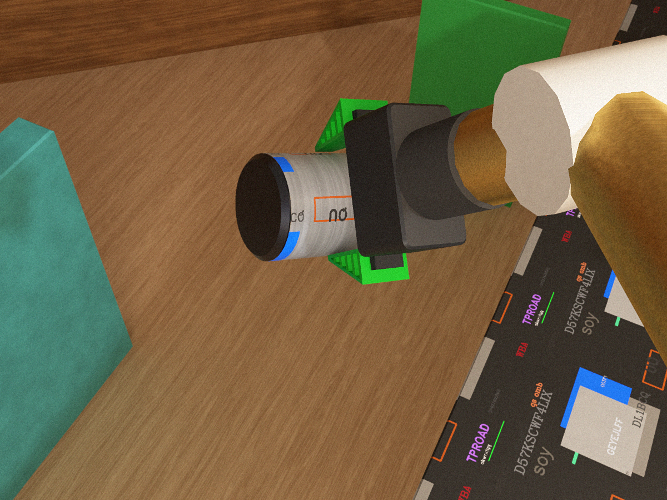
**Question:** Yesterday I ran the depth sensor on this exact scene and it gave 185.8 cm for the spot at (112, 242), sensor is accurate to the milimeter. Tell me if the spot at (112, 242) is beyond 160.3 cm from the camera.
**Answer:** yes

